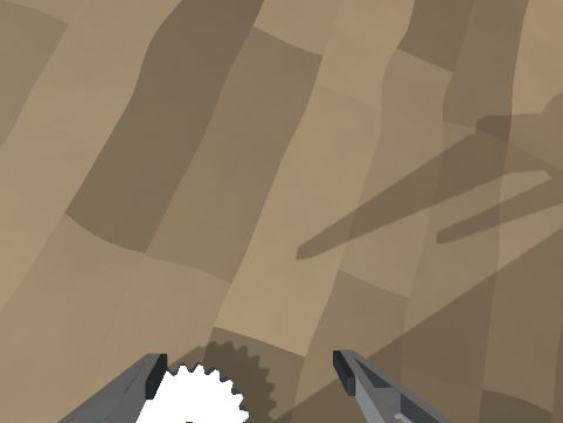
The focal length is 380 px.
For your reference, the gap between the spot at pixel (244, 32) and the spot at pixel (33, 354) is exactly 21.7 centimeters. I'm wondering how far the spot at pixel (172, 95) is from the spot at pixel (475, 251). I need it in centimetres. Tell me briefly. 20.7 centimeters
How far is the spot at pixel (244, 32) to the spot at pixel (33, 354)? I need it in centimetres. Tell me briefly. Straight line: 21.7 centimeters.
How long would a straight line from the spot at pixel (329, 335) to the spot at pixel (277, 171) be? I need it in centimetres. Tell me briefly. Straight line: 9.6 centimeters.
